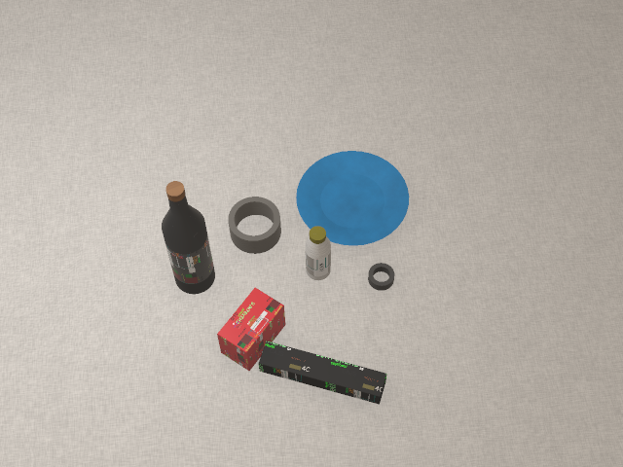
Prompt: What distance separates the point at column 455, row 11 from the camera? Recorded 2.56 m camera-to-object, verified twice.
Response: 2.56 m.

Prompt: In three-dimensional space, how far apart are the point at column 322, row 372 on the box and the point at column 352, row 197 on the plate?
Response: 0.43 m.

